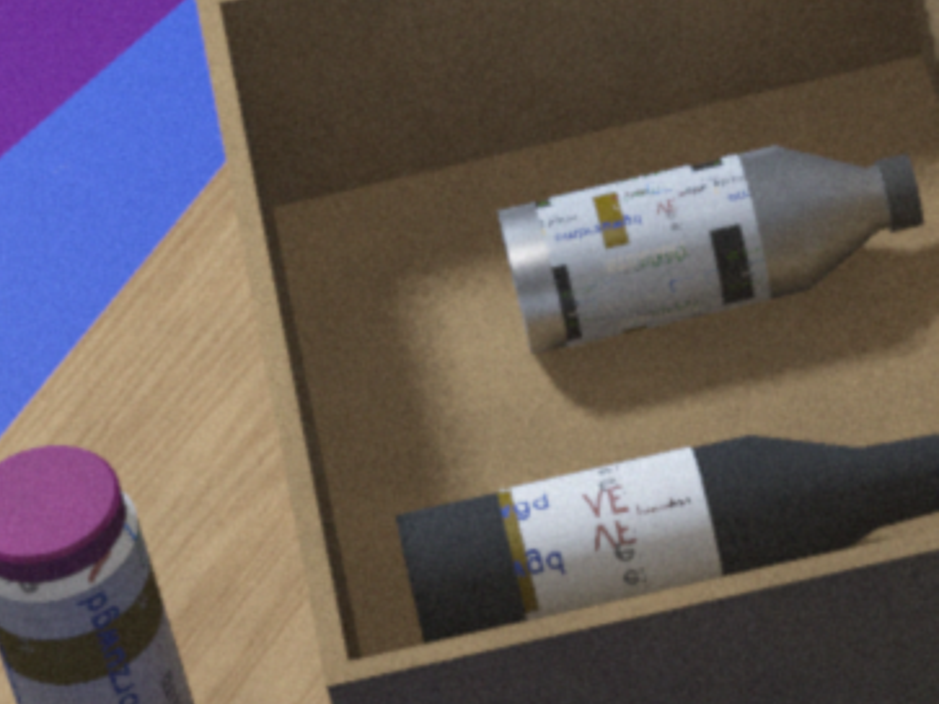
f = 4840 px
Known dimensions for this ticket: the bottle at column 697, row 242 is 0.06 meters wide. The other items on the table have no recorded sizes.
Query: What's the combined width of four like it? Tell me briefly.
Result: That would be 0.24 meters.
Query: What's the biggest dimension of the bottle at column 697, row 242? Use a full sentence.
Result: The longest visible dimension of the bottle at column 697, row 242 is 0.17 meters.
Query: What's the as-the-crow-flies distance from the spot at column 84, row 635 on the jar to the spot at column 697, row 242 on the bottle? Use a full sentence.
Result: The Euclidean distance from the spot at column 84, row 635 on the jar to the spot at column 697, row 242 on the bottle measures 0.33 meters.
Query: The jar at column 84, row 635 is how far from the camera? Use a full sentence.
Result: The camera sees the jar at column 84, row 635 at a depth of 1.8 meters.
